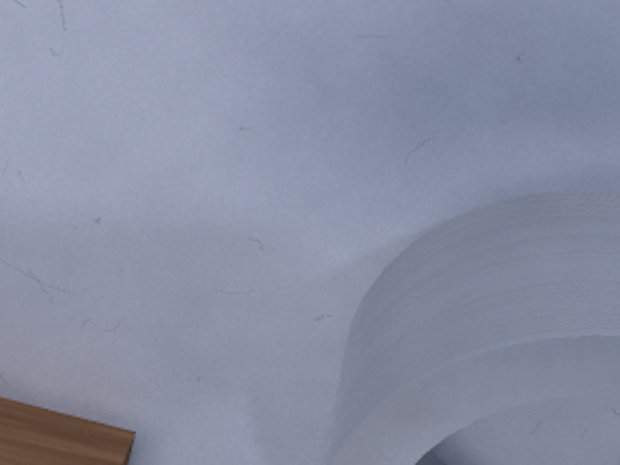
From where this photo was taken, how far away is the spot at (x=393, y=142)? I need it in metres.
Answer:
0.195
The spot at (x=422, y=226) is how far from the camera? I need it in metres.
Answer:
0.204
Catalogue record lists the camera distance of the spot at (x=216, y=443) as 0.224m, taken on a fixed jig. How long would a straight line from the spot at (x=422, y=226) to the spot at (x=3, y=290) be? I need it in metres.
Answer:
0.086
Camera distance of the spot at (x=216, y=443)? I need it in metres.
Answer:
0.224
